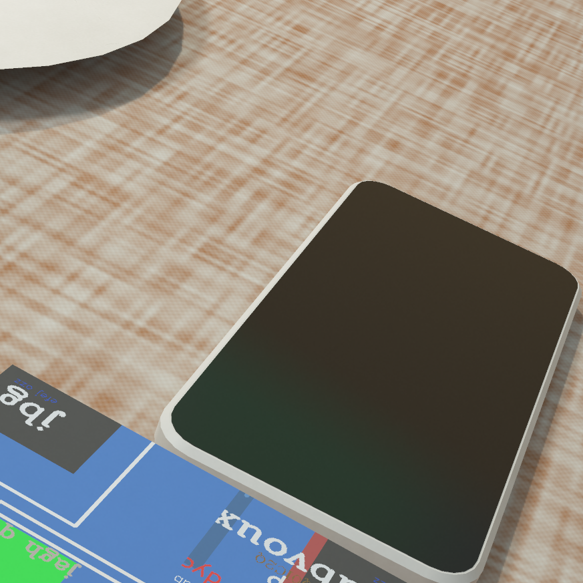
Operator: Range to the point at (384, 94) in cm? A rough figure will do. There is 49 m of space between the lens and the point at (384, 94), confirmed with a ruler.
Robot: Roughly 49 cm. The 49 m figure must have the wrong number or unit.
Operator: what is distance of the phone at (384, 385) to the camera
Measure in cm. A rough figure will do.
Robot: Approx. 32 cm.
